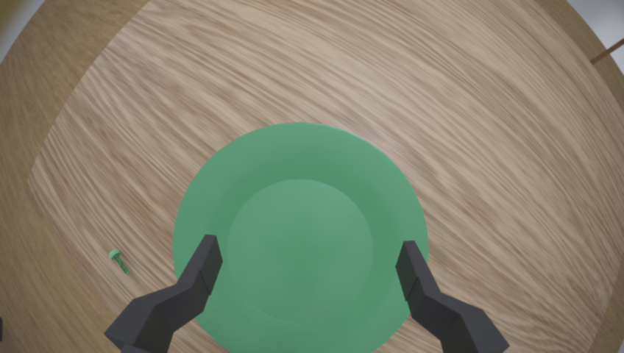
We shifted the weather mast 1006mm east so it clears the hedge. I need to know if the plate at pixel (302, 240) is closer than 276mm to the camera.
Yes.

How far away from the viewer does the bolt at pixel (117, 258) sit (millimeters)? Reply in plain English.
About 218mm.

